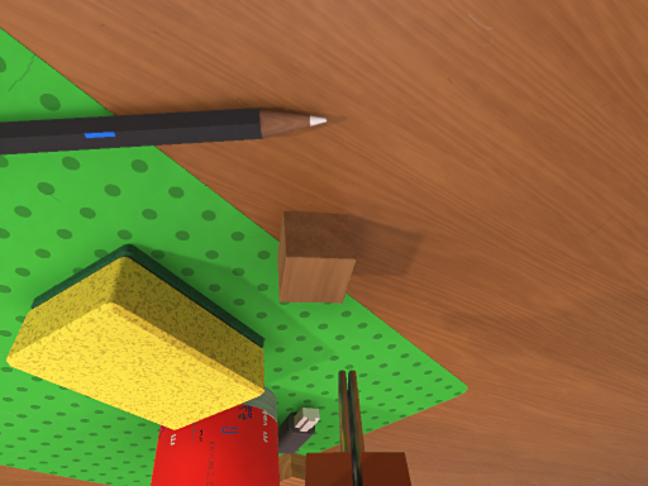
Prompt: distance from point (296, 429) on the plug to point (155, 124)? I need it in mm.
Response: 219 mm

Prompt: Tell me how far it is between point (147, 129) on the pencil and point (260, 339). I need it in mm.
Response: 123 mm

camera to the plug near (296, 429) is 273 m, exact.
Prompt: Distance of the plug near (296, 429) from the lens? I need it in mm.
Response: 273 m can't be right. It looks like about 273 mm.

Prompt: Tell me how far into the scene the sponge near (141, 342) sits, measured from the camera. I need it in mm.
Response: 155 mm

